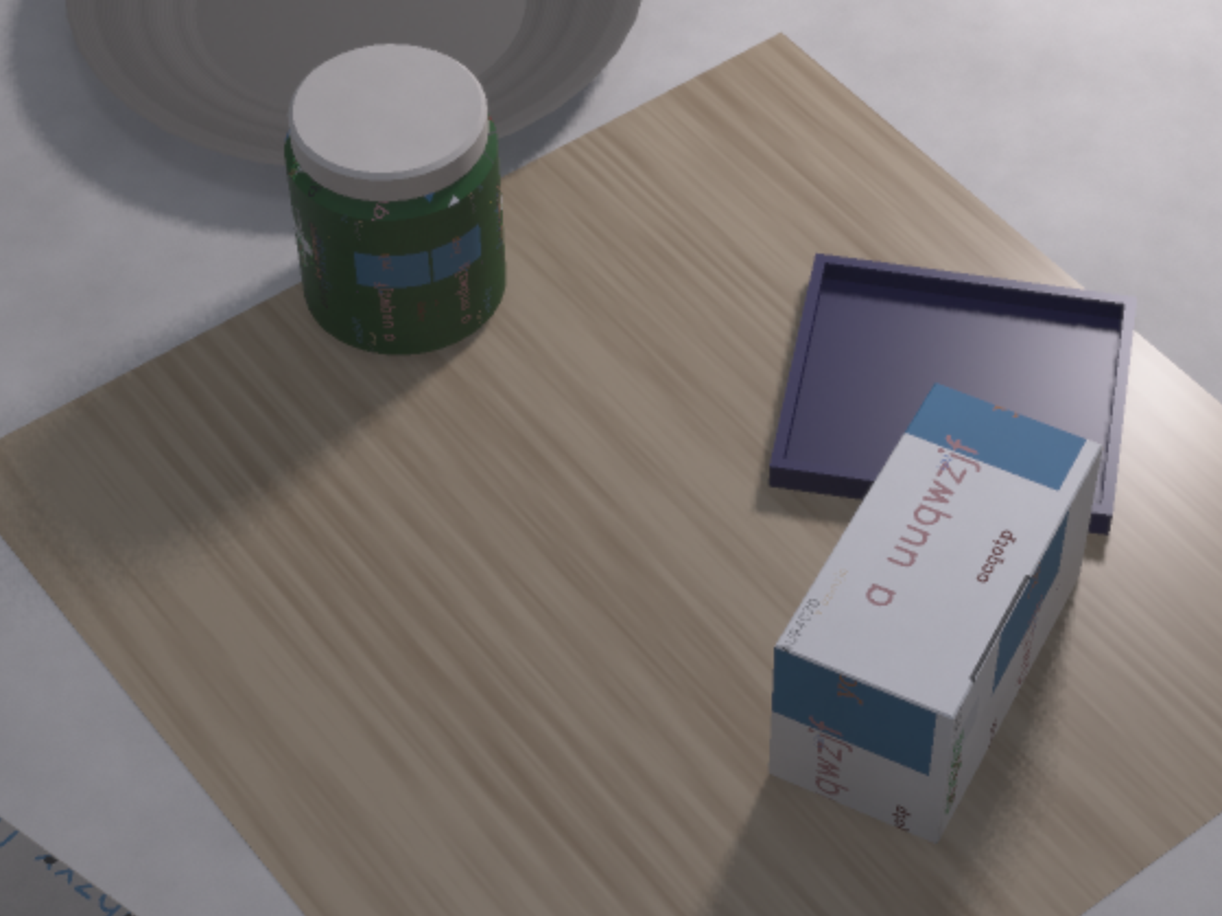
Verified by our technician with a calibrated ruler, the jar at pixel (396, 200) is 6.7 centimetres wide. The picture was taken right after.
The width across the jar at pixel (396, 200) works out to 6.7 centimetres.
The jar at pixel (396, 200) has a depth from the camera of 91 centimetres.
